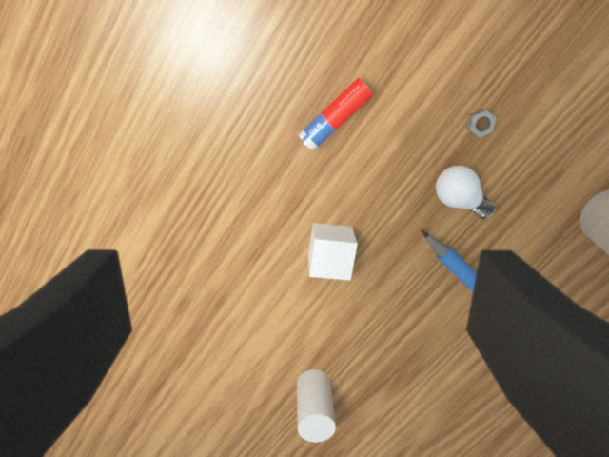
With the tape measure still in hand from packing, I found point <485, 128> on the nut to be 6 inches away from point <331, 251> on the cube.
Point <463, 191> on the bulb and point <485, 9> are 5.1 inches apart.
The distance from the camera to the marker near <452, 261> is 14.4 inches.
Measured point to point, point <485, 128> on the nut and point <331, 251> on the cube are 6 inches apart.
